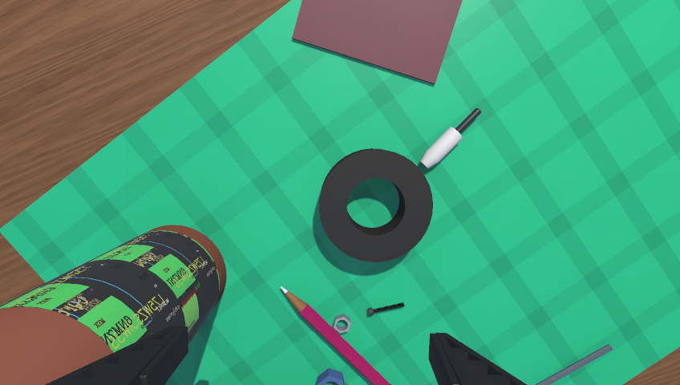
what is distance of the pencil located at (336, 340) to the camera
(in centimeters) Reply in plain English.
The distance from the camera to the pencil located at (336, 340) is 23.7cm.
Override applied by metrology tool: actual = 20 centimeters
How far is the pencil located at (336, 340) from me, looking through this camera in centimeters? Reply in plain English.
The range from the camera to the pencil located at (336, 340) is 20cm.
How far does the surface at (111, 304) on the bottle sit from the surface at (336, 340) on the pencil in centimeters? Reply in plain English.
Between the surface at (336, 340) on the pencil and the surface at (111, 304) on the bottle, the distance is 11.6cm.
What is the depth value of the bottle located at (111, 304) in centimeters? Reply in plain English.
In camera coordinates, the bottle located at (111, 304) has a depth of 11.4cm.
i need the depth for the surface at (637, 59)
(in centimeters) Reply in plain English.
The surface at (637, 59) has a depth from the camera of 19.1cm.
